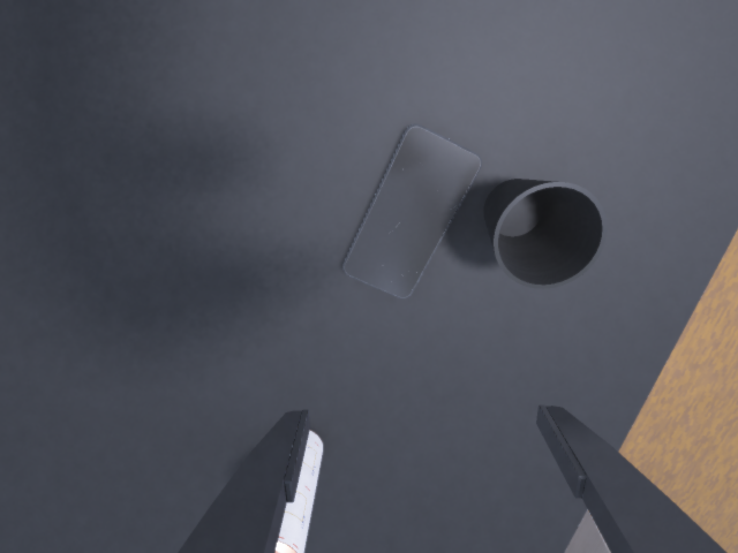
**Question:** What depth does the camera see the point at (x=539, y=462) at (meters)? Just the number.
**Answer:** 0.459

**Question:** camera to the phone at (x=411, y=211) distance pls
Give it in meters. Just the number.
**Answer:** 0.352

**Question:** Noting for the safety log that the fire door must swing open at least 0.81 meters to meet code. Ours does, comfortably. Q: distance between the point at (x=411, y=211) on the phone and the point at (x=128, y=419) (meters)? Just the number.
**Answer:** 0.378

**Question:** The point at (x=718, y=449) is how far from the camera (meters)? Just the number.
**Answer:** 1.506

